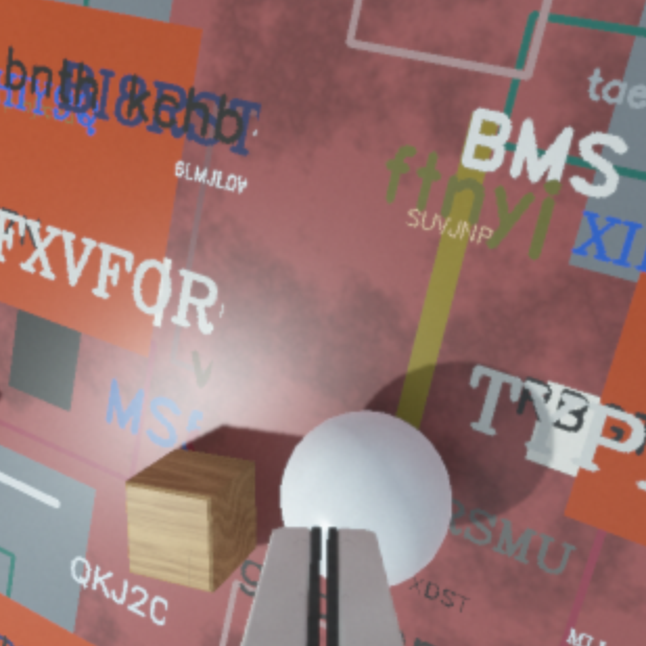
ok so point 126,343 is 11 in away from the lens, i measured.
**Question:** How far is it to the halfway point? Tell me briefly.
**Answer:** That comes to 5.5 in.

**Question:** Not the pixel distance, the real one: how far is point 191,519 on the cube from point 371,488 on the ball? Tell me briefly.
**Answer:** It comes to 2.7 in.

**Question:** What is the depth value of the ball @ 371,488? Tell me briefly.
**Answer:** The depth is 8 in.

